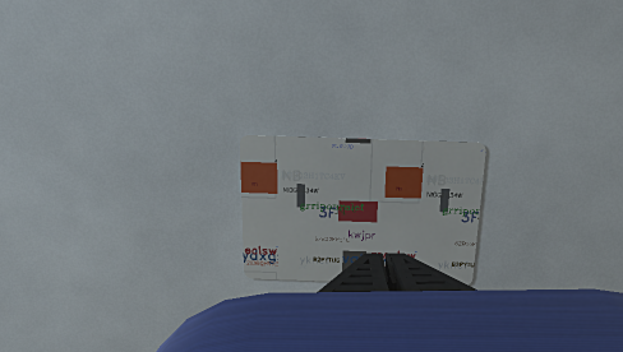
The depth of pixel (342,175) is 16.6 cm.
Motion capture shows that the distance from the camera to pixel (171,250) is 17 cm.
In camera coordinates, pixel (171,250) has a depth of 17 cm.
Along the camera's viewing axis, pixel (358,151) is 15.5 cm out.
